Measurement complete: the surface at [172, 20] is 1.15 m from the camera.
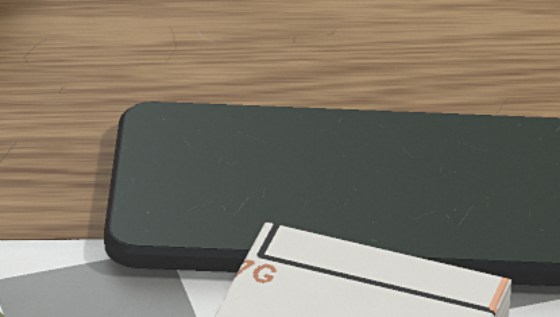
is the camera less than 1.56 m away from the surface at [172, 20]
yes

